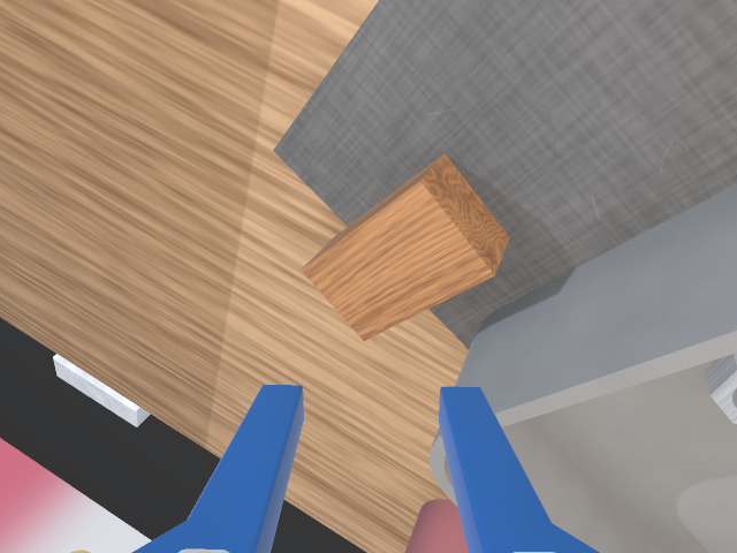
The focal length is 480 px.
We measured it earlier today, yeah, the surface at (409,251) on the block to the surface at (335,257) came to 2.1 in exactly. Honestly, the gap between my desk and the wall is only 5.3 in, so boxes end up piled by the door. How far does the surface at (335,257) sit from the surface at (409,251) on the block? 2.1 in.
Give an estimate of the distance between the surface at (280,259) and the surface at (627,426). Approximately 11.7 in.
